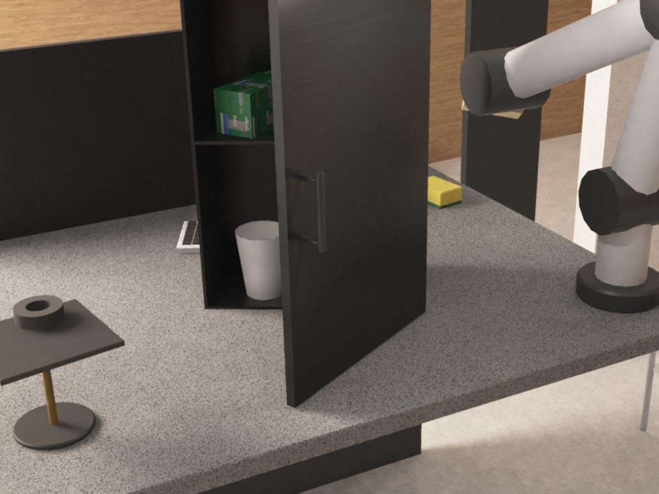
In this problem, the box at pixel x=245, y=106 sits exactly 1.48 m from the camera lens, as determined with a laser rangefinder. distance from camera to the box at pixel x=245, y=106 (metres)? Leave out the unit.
1.48

